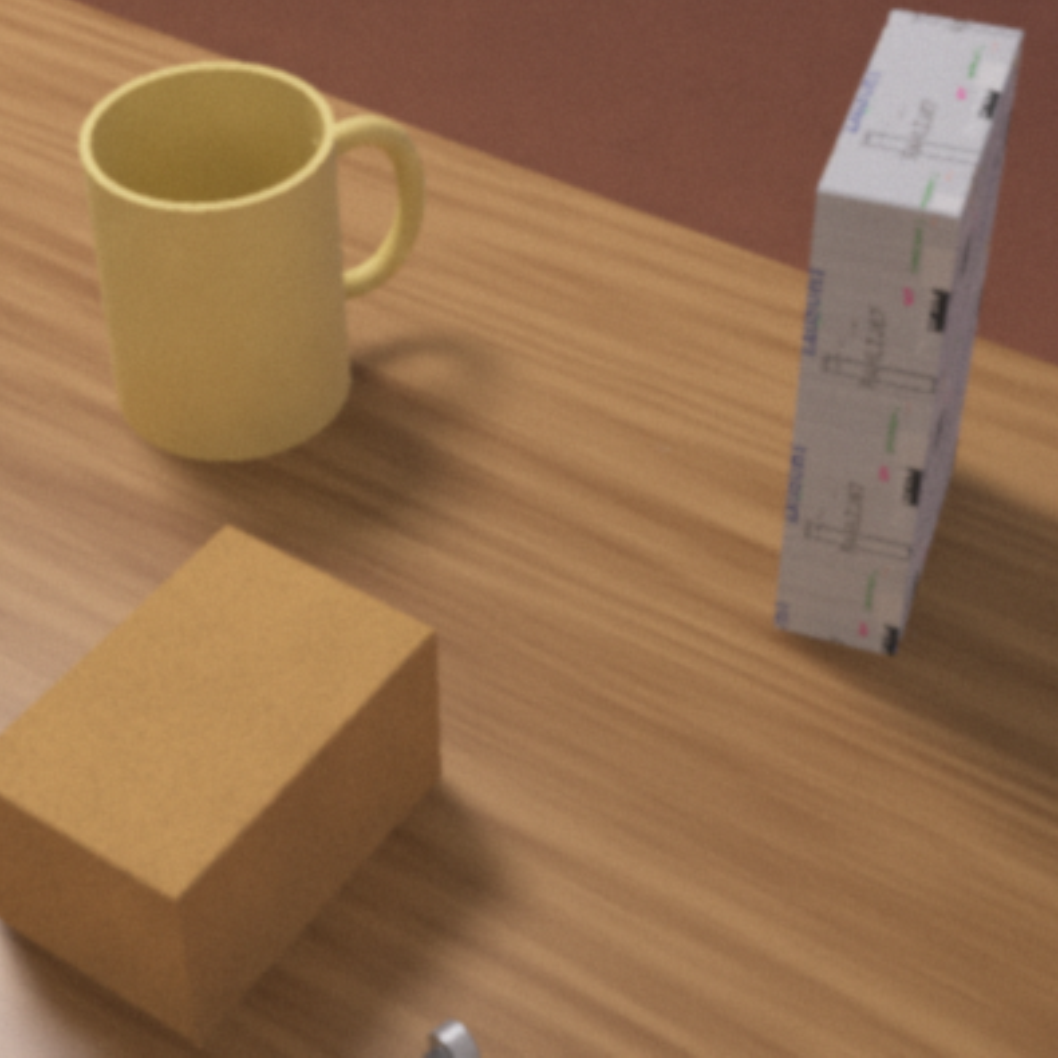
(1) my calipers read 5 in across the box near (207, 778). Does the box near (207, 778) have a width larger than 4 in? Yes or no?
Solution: Yes
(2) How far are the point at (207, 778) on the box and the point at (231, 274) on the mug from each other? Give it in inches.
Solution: 7
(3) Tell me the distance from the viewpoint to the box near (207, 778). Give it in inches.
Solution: 24
